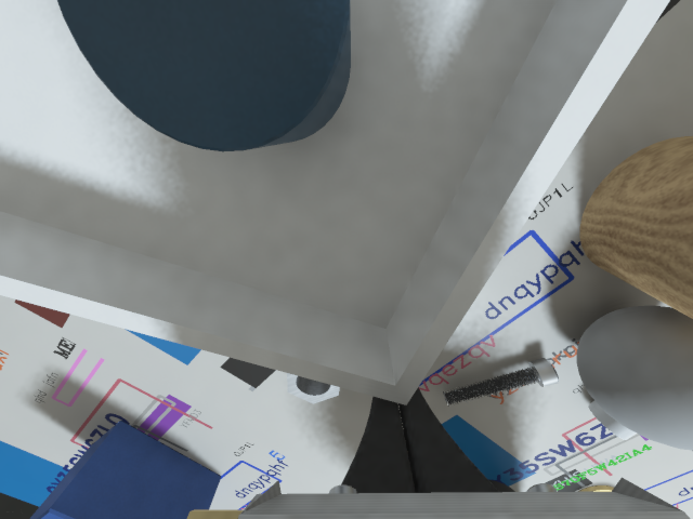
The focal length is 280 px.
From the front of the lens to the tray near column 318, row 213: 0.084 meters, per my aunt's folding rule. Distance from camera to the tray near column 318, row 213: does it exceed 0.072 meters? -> yep
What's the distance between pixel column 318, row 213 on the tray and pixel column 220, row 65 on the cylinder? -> 0.049 meters
